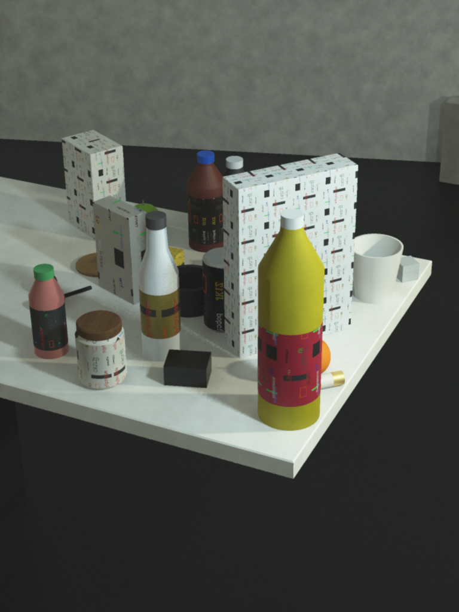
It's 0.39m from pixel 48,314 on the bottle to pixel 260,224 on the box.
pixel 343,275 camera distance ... 2.05m.
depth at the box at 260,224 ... 1.92m.
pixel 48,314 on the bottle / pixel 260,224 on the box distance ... 0.39m.
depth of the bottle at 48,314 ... 1.99m.
